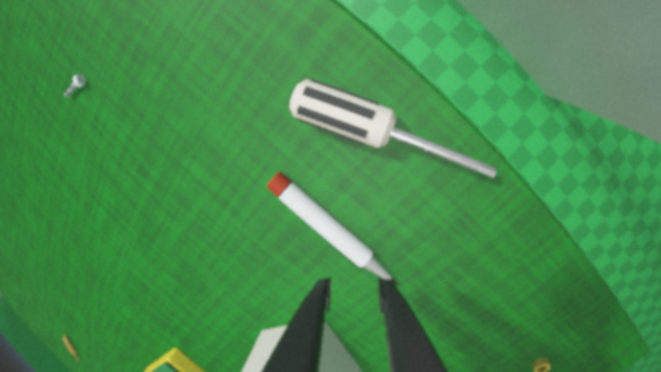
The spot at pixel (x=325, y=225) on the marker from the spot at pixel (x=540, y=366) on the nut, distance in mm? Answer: 201
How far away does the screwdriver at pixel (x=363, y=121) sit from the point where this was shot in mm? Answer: 154
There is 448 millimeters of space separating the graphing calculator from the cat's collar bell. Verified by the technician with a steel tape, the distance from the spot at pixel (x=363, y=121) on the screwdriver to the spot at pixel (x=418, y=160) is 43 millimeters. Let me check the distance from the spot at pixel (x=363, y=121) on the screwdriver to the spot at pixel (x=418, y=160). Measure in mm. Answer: 43
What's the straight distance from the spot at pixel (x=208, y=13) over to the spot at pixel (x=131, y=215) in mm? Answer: 166
